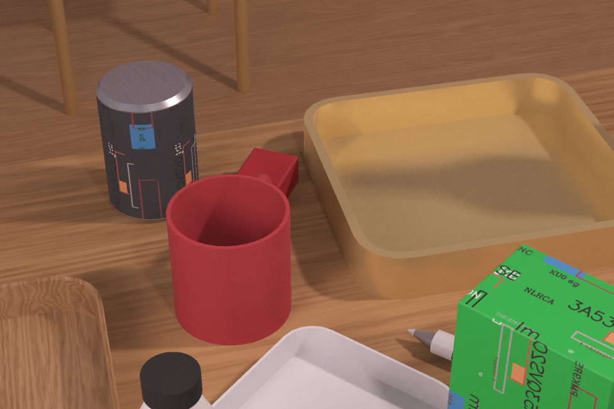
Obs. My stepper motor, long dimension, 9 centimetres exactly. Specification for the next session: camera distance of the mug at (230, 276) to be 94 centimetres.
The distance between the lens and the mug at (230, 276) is 80 centimetres.
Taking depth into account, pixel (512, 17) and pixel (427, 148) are 198 centimetres apart.
